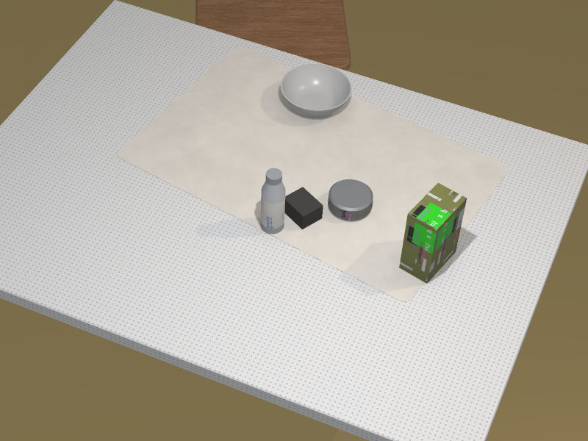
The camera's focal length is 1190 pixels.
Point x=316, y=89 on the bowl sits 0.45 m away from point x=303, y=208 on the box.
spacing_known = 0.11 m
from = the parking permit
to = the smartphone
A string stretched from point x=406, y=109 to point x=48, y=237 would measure 0.93 m.
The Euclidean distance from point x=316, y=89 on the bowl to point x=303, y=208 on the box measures 0.45 m.
